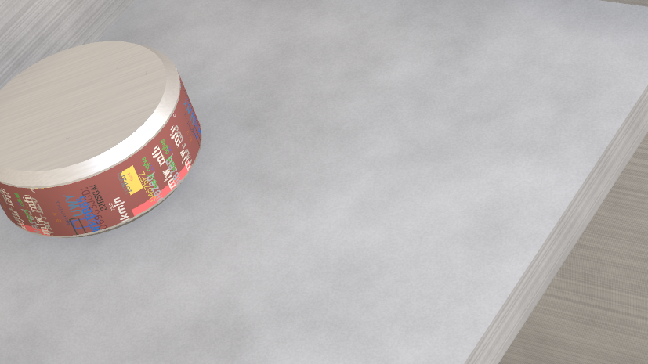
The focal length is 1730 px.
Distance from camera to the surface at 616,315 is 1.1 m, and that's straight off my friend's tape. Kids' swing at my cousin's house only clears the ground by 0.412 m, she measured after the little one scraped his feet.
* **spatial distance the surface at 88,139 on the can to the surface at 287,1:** 0.181 m
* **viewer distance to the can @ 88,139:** 0.868 m
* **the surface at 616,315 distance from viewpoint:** 1.1 m
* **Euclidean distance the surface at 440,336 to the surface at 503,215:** 0.078 m
